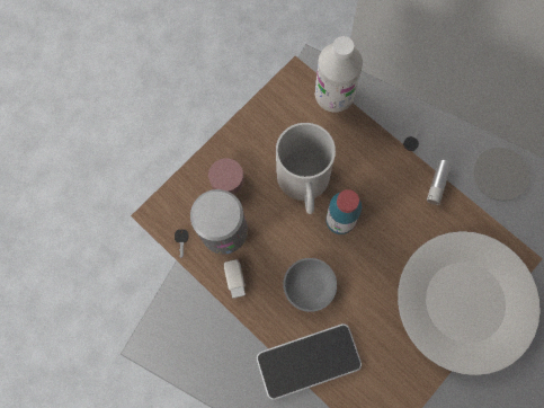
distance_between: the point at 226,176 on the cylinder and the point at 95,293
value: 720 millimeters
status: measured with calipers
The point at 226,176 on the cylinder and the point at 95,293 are 720 millimeters apart.
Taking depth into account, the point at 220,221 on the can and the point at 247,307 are 142 millimeters apart.
